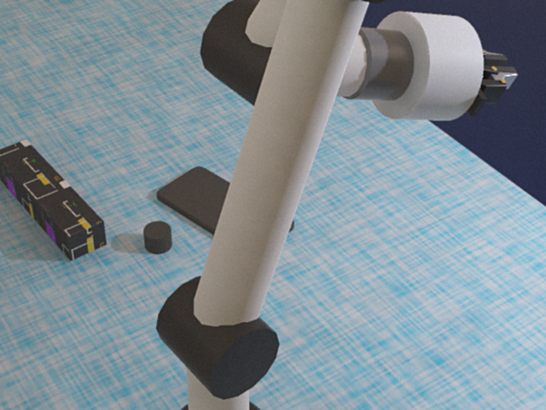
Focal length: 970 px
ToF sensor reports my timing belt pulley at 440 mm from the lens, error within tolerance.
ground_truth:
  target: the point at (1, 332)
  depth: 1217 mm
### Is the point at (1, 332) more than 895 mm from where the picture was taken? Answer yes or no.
yes

